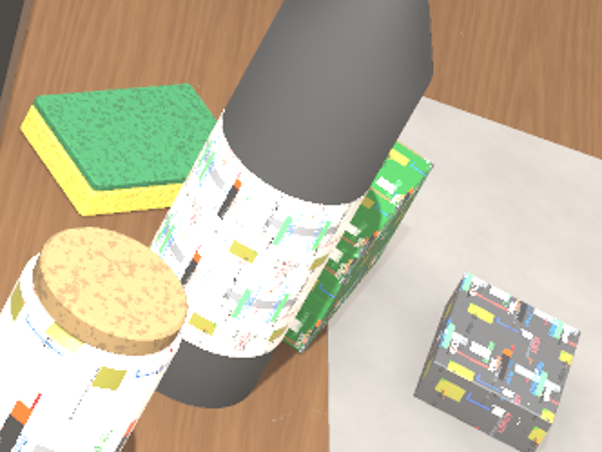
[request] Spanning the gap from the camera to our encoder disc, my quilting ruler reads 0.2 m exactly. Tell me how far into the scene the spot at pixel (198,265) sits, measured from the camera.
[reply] approximately 2.46 m
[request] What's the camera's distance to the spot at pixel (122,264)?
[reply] approximately 2.34 m
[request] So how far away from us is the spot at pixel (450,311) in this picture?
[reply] approximately 2.63 m
